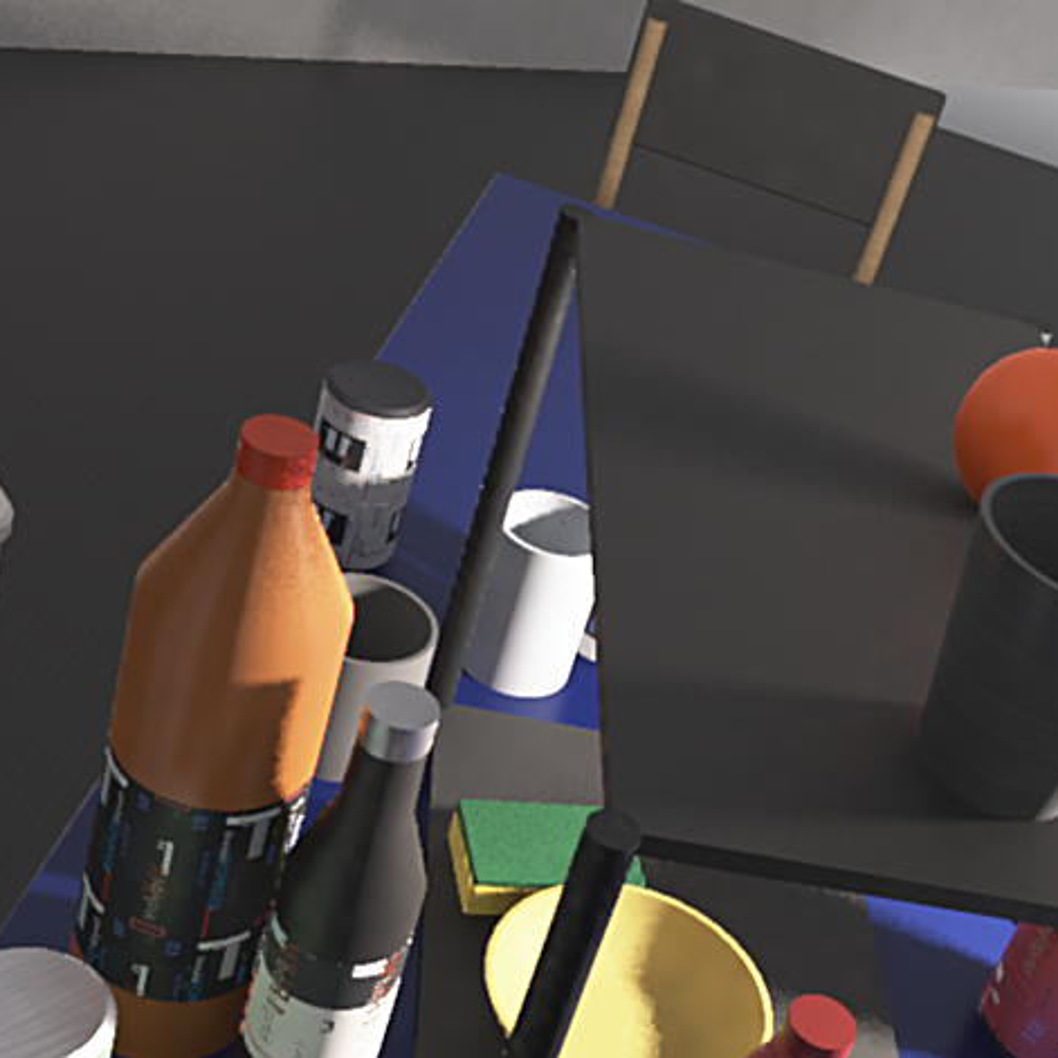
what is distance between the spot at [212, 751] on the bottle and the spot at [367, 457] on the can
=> 42.3 centimetres
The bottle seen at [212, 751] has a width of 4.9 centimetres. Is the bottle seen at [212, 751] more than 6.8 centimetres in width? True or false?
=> False
